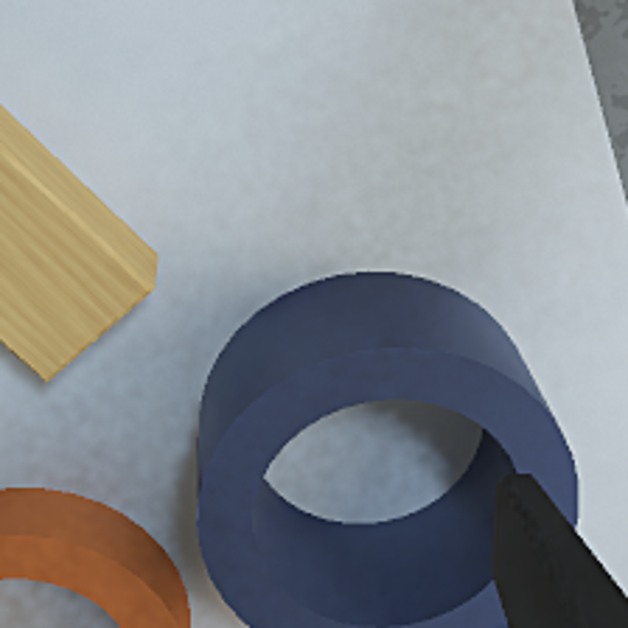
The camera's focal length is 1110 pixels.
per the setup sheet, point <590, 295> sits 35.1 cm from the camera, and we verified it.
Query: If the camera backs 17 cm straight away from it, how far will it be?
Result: That comes to 52.1 cm.
